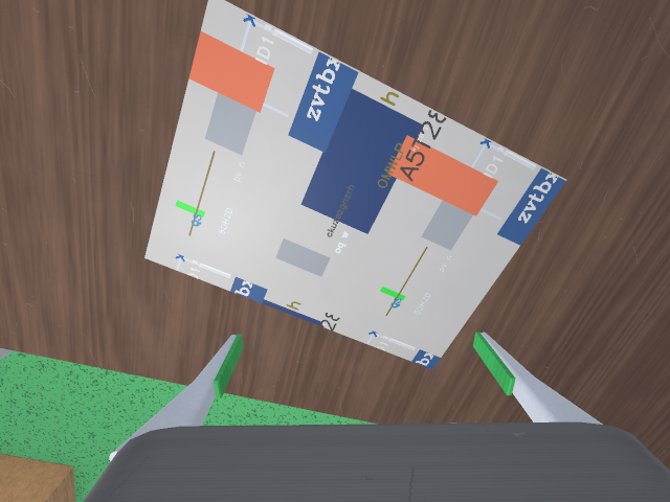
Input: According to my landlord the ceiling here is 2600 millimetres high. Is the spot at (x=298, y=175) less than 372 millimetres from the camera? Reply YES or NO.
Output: YES
